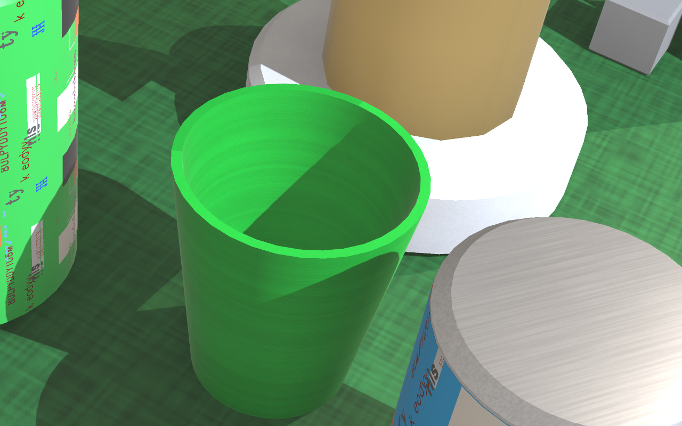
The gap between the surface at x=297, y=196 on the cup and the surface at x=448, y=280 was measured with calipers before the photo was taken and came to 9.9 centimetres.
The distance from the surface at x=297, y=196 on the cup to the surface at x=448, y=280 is 9.9 centimetres.
